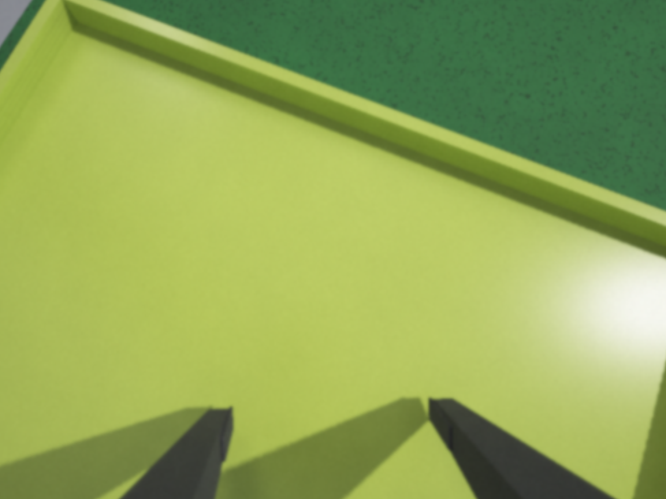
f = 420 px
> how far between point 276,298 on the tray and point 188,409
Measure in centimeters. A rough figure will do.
5 centimetres.
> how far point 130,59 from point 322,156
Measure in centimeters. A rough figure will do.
9 centimetres.
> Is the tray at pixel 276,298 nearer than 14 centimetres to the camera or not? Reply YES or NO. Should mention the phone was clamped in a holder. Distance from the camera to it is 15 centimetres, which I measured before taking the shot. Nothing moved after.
NO.
